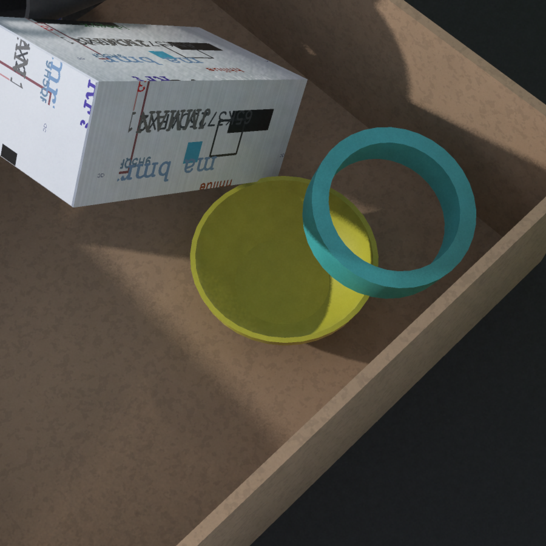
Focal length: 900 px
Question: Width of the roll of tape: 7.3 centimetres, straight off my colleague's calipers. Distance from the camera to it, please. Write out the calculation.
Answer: Real span ≈ 7.3 cm (as stated)
Endpoints: (328, 153), (448, 273)
Apparent span = sqrt((448 - 328)^2 + (273 - 153)^2) = 170 px
Depth = focal length * real span / apparent span = 900 * 7.3 / 170 = 38.6 cm
